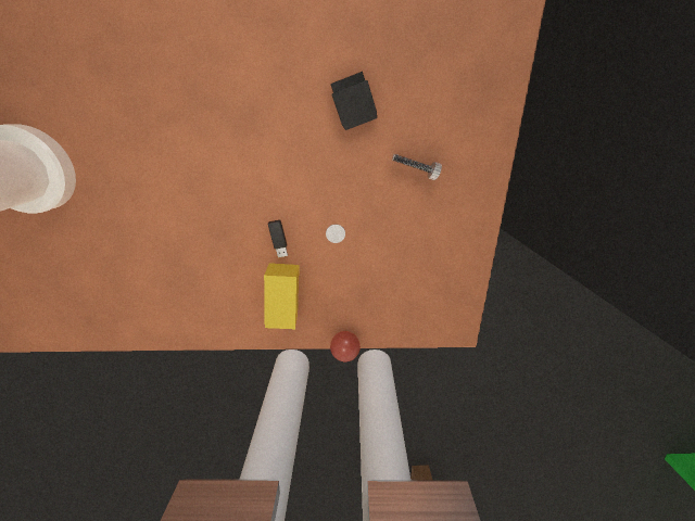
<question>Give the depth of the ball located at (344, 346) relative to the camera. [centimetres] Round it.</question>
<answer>Approximately 44 centimetres</answer>
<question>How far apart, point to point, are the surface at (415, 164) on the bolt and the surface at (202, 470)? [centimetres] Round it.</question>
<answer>Approximately 180 centimetres</answer>
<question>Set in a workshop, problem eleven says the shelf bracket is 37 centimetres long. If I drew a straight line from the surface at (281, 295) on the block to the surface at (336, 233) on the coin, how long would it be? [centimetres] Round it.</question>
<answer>Approximately 10 centimetres</answer>
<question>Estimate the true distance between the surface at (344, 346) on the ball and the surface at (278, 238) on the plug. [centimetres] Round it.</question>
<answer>Approximately 16 centimetres</answer>
